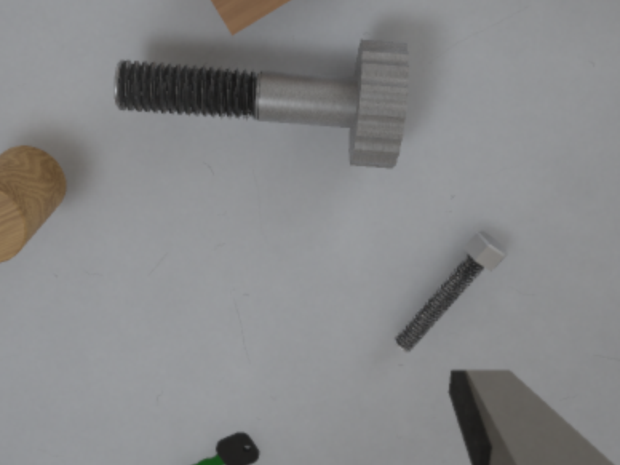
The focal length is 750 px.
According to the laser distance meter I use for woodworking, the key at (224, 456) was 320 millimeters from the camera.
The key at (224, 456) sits 320 millimeters from the camera.
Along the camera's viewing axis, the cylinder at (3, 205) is 232 millimeters out.
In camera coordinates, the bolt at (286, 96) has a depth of 232 millimeters.
